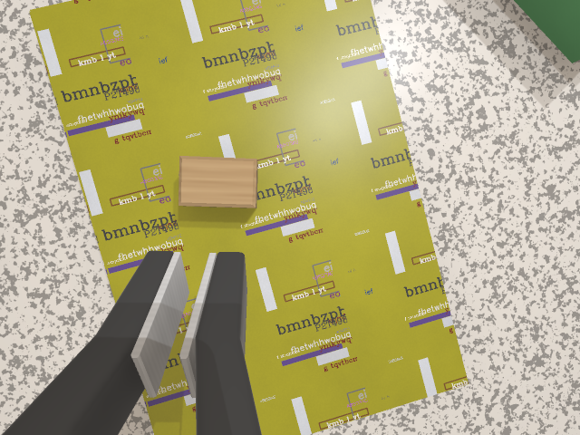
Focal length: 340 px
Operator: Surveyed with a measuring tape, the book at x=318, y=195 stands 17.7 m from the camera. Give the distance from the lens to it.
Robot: That 17.7 m doesn't fit this picture. I'd estimate 17.7 cm.
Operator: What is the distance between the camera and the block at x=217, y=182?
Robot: about 15 cm
